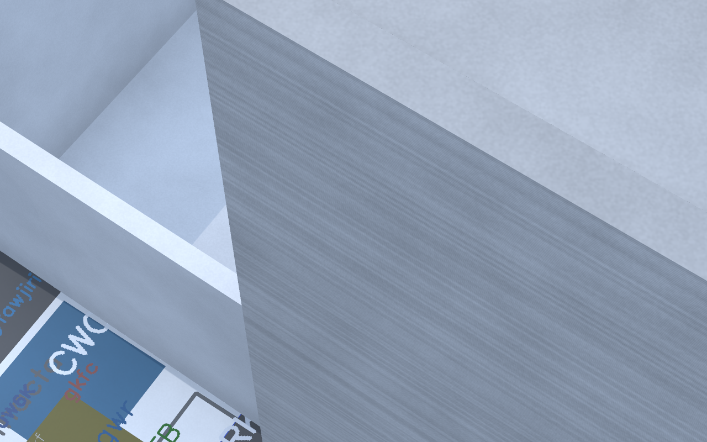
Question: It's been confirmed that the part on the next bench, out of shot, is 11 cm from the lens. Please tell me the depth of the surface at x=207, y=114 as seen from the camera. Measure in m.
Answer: Somewhere near 0.589 meters.

